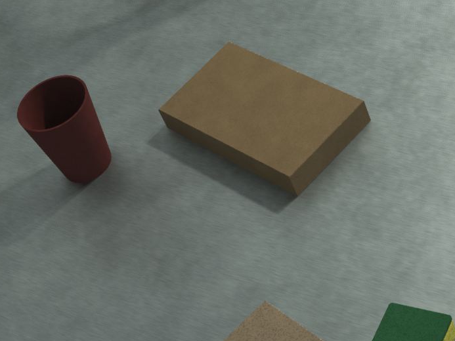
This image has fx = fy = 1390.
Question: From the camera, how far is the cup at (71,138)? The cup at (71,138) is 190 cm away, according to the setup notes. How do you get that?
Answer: Distance = 190.0 cm (given)
There's nothing to calculate: the depth is 190.0 cm.
